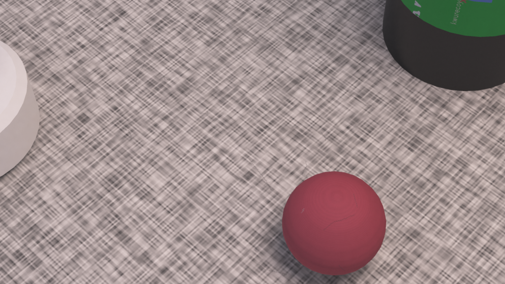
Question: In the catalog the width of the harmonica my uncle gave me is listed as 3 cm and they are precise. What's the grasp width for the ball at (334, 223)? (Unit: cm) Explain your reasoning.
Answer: Depth ~ 37.2 cm
Endpoints: (282, 216), (385, 229)
Span in pixels = sqrt((385 - 282)**2 + (229 - 216)**2) = 104 px
Focal length ~ 920 px
True span = depth * span in pixels / focal length = 37.2 * 104 / 920 = 4.2 cm
